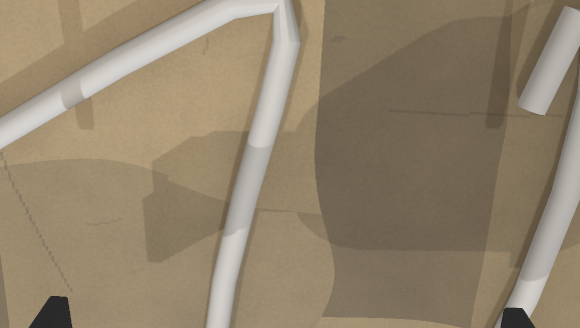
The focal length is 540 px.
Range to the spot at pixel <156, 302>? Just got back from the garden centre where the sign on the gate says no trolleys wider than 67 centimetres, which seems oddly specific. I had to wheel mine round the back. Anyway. 15.5 centimetres
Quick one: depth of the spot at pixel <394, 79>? 13.2 centimetres
